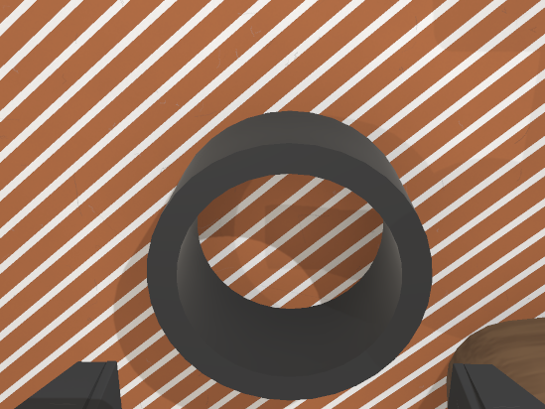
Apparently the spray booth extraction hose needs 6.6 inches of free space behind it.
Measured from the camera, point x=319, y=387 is 9 inches away.
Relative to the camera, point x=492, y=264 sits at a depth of 10.3 inches.
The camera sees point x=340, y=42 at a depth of 9.1 inches.
